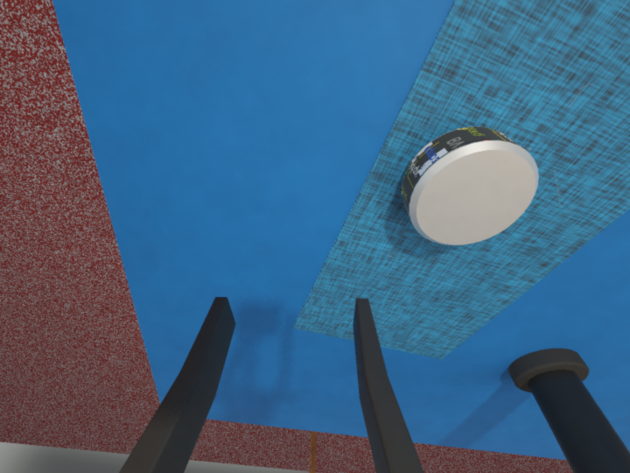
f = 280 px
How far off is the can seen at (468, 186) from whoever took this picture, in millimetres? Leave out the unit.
190
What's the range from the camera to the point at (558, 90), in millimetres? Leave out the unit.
184
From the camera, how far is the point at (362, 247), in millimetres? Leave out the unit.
273
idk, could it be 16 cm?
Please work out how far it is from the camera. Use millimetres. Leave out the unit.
273
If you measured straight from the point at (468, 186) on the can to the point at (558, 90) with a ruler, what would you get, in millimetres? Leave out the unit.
82
